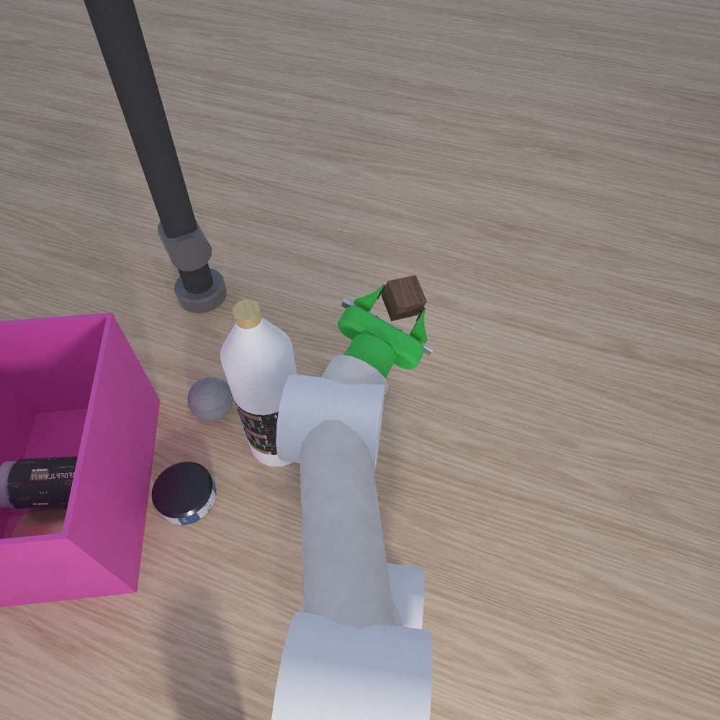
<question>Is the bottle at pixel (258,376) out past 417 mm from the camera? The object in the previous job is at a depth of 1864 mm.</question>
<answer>yes</answer>
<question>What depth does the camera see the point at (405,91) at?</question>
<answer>It's 1471 mm away.</answer>
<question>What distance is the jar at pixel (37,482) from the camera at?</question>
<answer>Depth: 735 mm.</answer>
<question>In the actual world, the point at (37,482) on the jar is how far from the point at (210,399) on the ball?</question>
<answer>approx 248 mm</answer>
